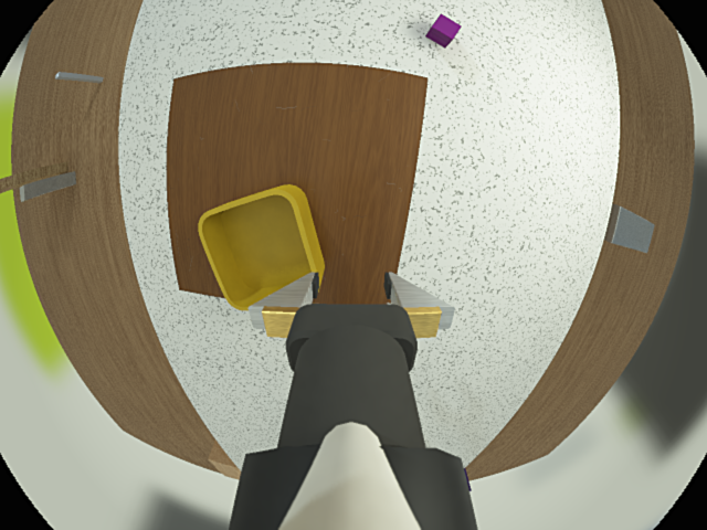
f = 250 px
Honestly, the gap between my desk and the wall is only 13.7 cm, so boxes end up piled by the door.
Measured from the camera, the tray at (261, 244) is 30 cm away.
